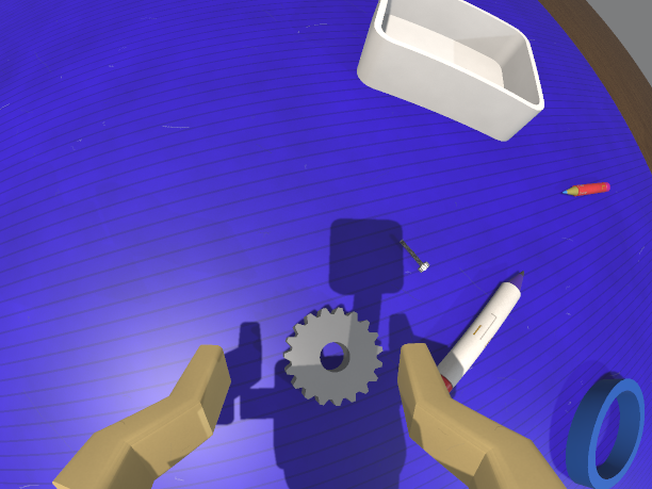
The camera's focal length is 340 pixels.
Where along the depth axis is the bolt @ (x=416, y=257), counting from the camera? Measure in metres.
0.193

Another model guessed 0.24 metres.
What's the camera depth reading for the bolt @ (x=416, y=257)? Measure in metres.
0.193

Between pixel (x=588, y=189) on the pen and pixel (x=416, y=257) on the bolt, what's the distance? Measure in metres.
0.203

